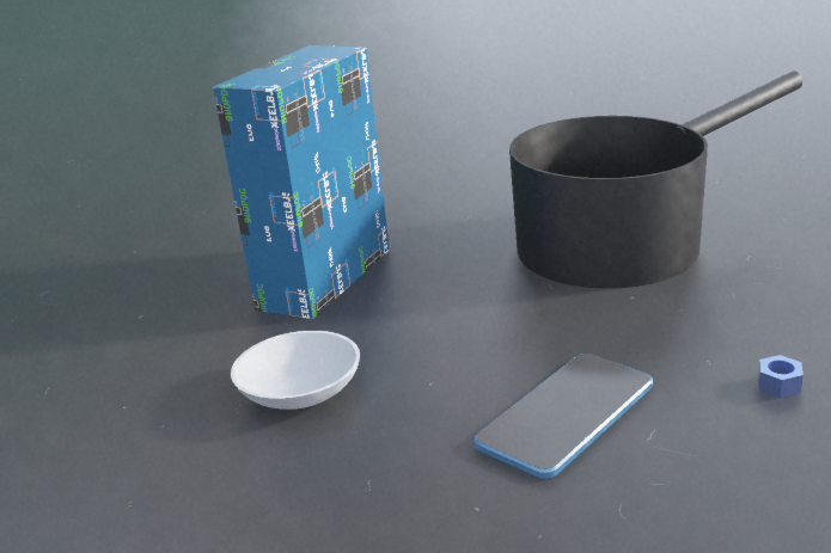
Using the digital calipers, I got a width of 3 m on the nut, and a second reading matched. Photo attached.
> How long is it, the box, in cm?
24 cm
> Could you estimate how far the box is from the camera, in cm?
84 cm
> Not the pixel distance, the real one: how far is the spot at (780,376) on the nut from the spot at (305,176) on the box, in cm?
44 cm
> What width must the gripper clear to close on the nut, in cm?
I think there's been a mix-up: it looks like 3 cm, not 3 m.
